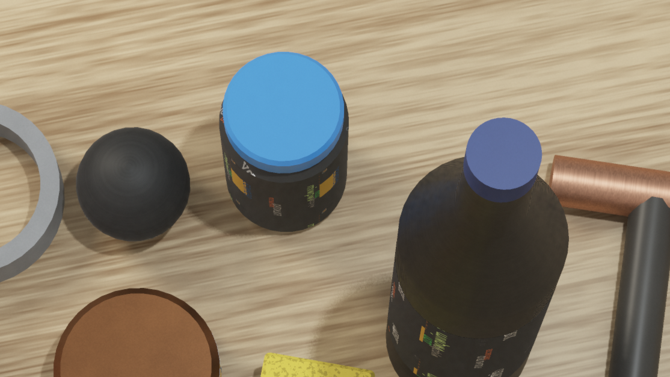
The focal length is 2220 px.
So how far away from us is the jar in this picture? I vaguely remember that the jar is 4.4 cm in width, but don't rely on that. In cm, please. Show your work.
Actual span ≈ 6.3 cm
Edges: (221, 141), (347, 141)
Span in pixels = 347 - 221 = 126 px
Distance from the camera = focal length × actual span / span in pixels = 2220 × 6.3 / 126 = 111.0 cm
